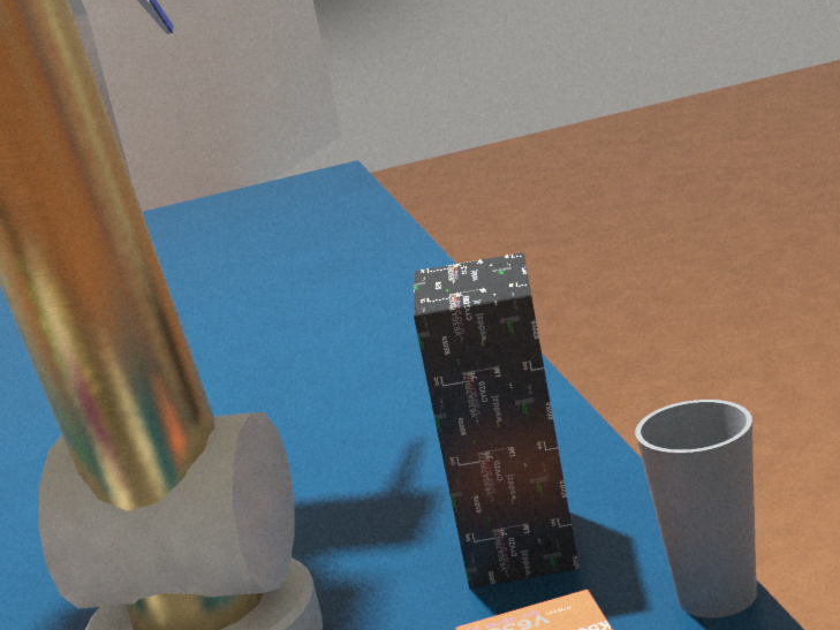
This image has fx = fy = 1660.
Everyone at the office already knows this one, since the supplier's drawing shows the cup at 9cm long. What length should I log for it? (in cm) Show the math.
Actual span = 9.0 cm, as given
Answer: 9.0 cm
